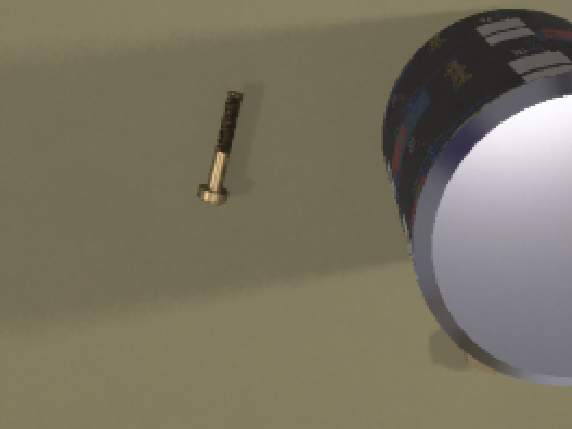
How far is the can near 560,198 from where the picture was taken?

approx. 26.3 centimetres

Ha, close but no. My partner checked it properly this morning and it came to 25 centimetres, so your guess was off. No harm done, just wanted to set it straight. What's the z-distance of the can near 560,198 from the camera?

25 centimetres

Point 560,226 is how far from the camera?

approx. 25.2 centimetres

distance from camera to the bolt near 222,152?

approx. 34.8 centimetres

